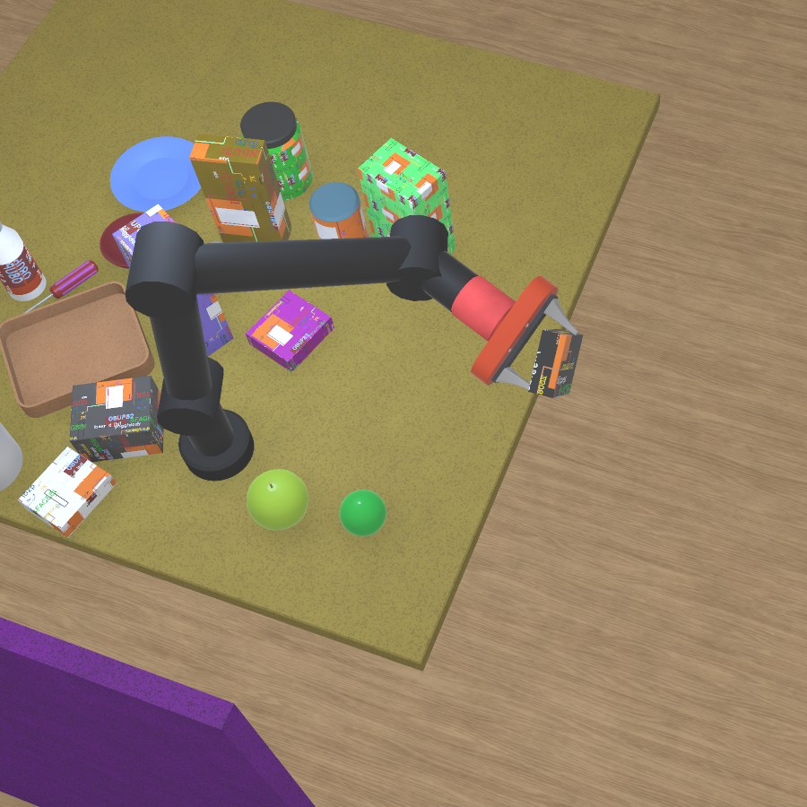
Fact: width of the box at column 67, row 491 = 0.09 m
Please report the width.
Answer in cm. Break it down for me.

Real size ≈ 9.0 cm (as stated)
No estimate is needed, so the answer is 9.0 cm.
